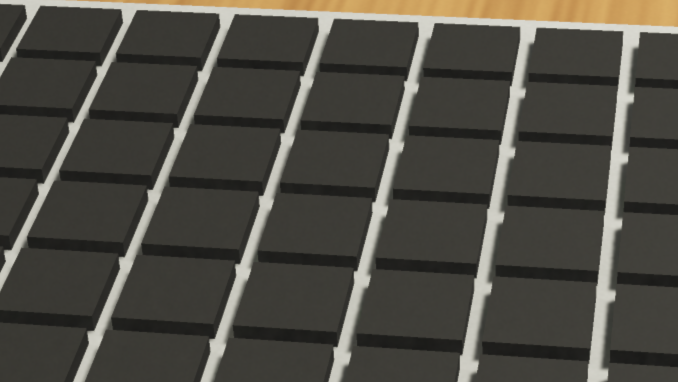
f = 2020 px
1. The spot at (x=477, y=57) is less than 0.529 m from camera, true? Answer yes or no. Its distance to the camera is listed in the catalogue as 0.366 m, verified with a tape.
Yes
